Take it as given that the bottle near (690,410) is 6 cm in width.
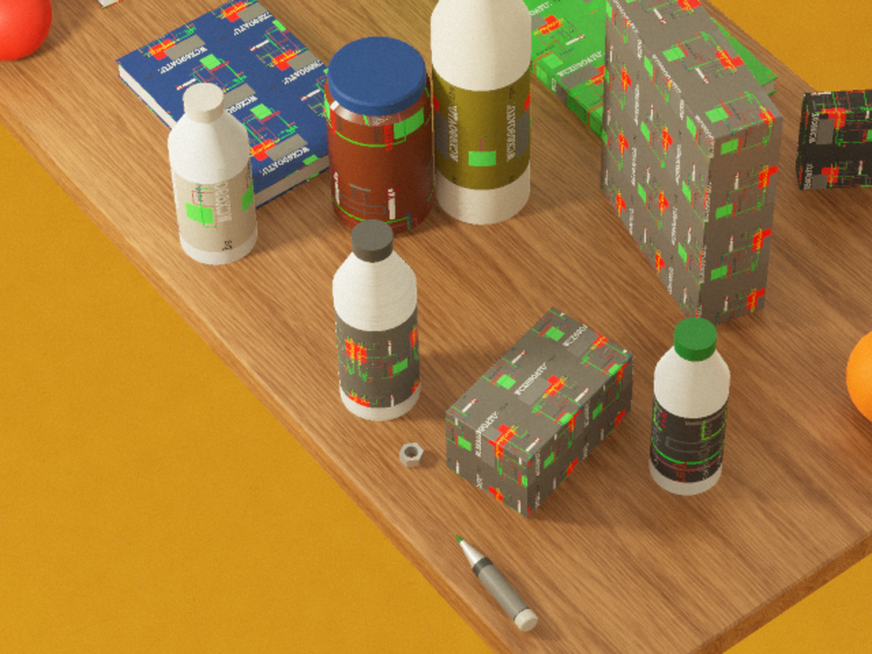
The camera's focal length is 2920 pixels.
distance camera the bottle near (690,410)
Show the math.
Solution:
Actual span ≈ 6.0 cm (your figure)
Endpoints: (652, 403), (727, 408)
Span in the image = √((727 − 652)² + (408 − 403)²) = 75 px
Depth = focal length × actual span ÷ span in the image = 2920 × 6.0 ÷ 75 = 233.6 cm
